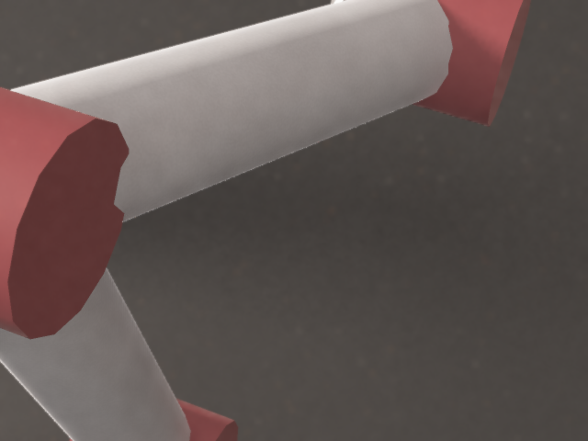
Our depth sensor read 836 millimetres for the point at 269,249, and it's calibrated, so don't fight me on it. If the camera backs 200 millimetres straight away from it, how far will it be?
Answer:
1036 millimetres
